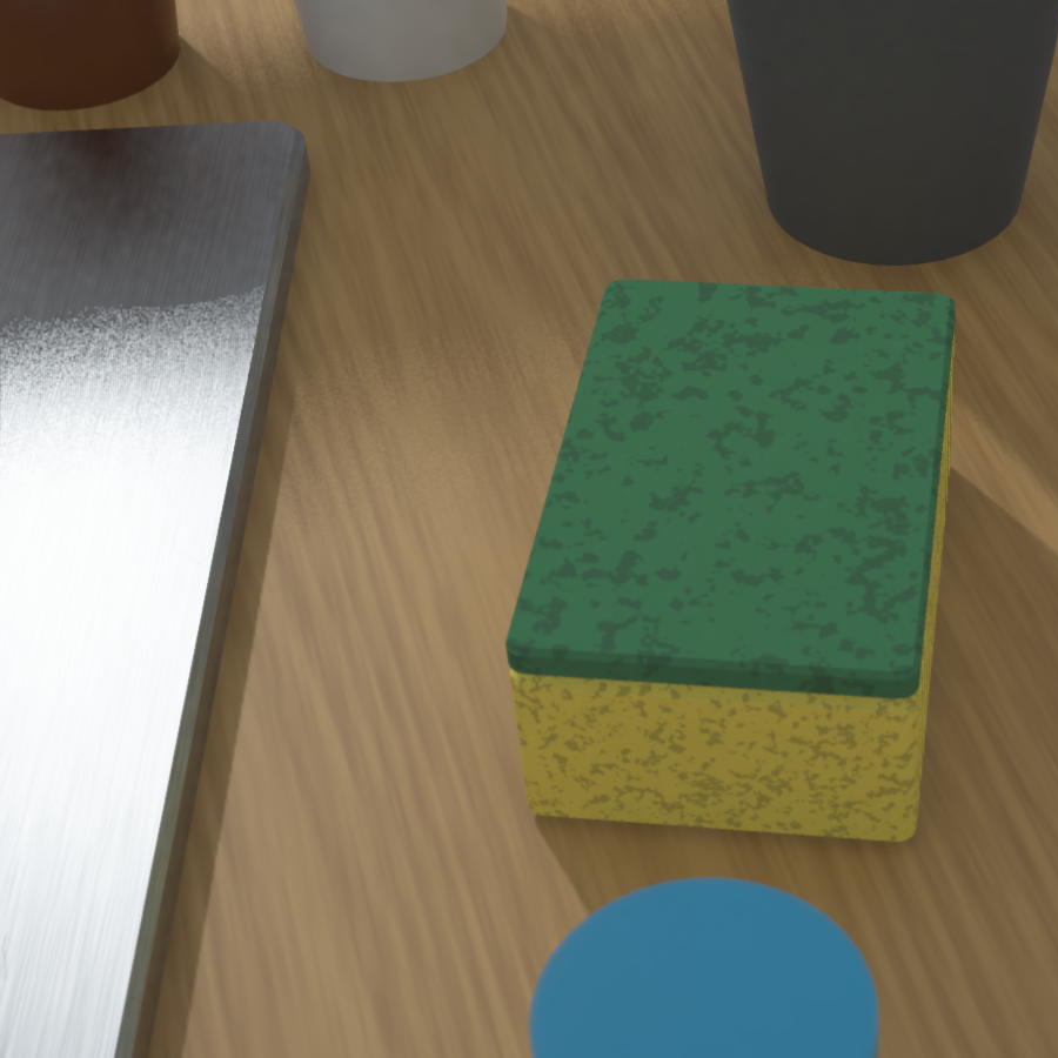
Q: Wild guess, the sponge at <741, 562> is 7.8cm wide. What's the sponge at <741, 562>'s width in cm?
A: 6.6
